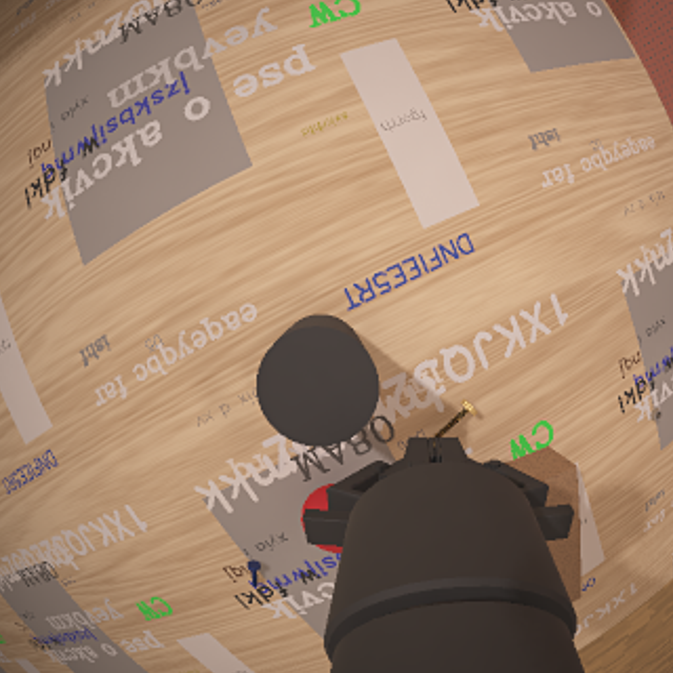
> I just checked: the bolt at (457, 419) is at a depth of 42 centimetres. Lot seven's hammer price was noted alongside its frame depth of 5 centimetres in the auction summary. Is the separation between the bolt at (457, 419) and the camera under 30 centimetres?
Nope.
